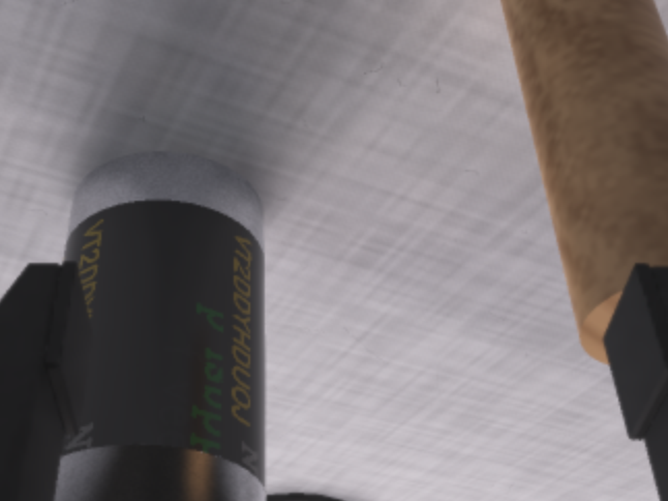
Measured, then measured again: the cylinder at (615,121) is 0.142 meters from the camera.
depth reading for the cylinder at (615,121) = 0.142 meters
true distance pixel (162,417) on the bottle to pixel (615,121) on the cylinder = 0.091 meters
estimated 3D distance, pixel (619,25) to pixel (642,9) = 0.007 meters
